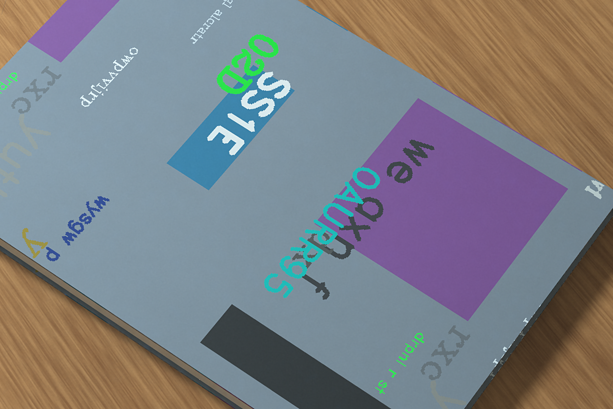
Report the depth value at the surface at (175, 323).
roughly 72.8 cm

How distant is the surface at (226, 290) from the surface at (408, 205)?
roughly 7.6 cm

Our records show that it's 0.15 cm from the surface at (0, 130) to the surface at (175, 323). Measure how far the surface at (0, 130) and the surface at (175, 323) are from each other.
I think there's been a mix-up: it looks like 10.6 cm, not 0.15 cm.

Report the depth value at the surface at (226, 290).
roughly 73.5 cm

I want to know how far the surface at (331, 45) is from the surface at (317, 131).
roughly 4 cm

